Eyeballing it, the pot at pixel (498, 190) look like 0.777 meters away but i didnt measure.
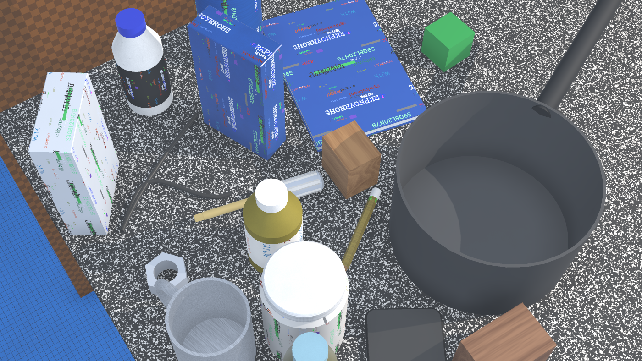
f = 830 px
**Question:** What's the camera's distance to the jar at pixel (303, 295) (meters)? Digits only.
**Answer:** 0.71

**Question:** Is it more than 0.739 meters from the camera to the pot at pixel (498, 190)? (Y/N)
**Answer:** Y

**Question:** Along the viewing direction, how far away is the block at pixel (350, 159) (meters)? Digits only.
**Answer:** 0.864

